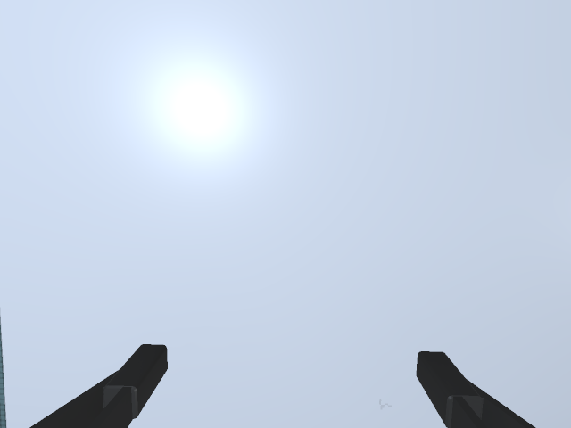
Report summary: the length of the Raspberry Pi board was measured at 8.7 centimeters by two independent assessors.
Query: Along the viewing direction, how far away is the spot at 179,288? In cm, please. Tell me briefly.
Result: About 13.6cm from the camera.
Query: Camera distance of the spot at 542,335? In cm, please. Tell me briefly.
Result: About 13.5cm.
